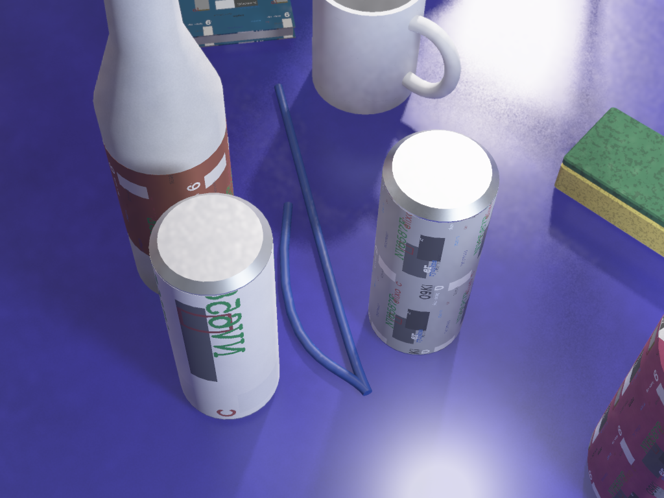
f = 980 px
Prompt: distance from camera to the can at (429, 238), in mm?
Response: 443

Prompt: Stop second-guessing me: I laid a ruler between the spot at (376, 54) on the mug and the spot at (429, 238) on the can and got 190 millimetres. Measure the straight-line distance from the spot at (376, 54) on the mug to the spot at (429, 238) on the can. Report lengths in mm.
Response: 190

